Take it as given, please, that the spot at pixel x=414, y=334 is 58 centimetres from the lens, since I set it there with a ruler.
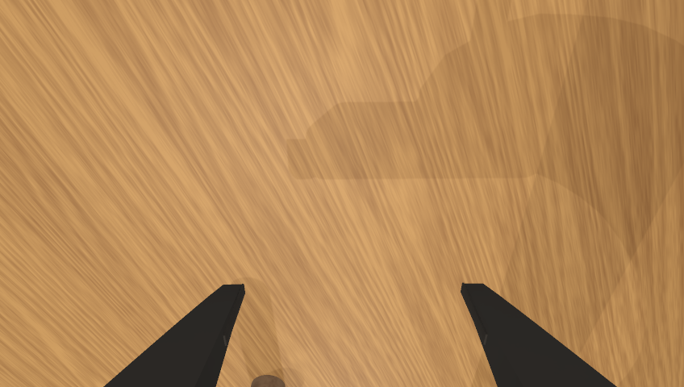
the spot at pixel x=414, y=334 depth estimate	58 centimetres
